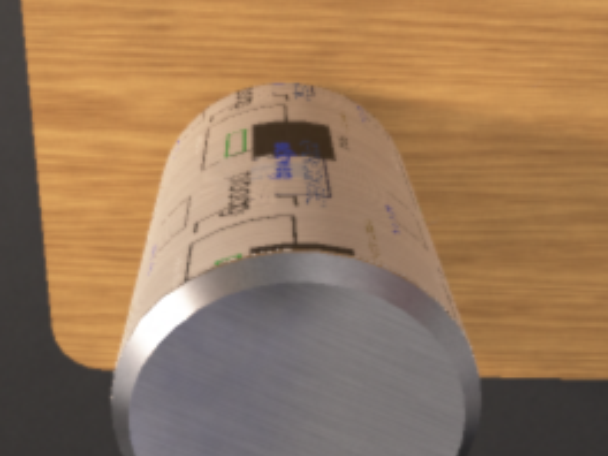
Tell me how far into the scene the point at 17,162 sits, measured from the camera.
Its depth is about 26.7 cm.
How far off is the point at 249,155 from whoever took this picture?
It's roughly 20.8 cm from the lens.
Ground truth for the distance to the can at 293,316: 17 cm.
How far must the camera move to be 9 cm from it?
That would be 8 cm.
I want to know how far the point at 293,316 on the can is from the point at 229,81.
I get 11.5 cm.
